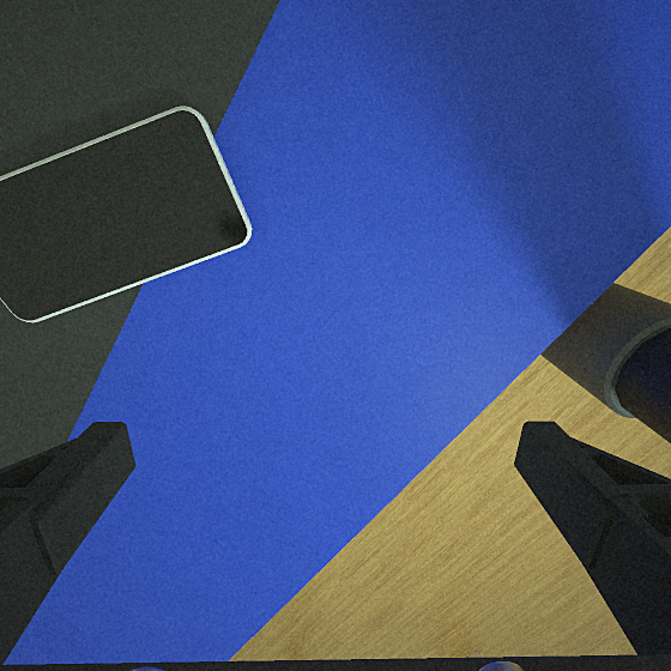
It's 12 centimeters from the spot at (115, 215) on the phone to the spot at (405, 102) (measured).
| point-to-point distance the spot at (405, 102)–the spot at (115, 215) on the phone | 12 centimeters |
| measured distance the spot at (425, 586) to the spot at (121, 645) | 119 centimeters |
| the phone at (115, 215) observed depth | 14 centimeters |
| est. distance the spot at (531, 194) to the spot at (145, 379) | 20 centimeters |
